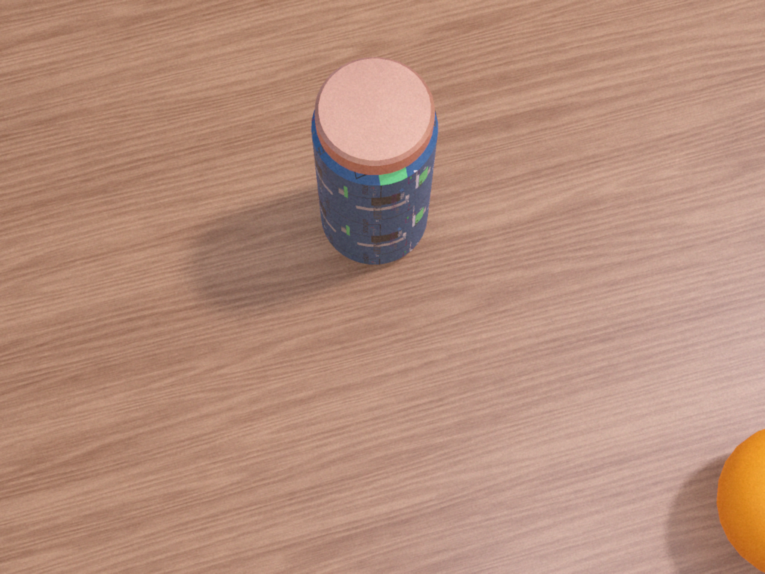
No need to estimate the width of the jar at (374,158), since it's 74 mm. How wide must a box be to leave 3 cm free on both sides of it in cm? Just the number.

13.4

